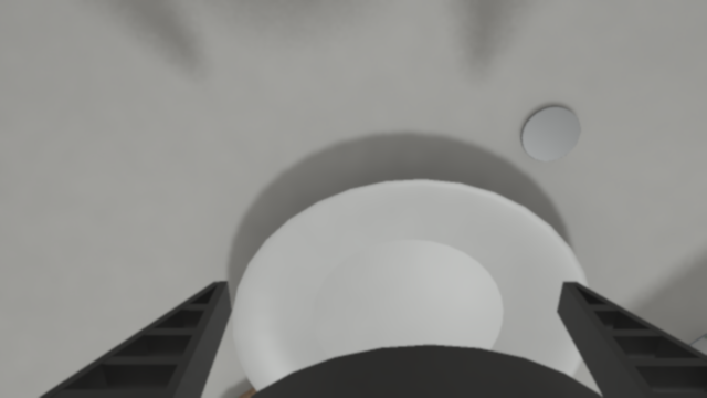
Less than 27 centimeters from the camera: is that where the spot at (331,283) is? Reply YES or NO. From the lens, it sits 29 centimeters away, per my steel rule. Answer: NO
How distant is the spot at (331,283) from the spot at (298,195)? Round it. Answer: 6 centimeters
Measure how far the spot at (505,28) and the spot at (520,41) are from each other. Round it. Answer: 1 centimeter
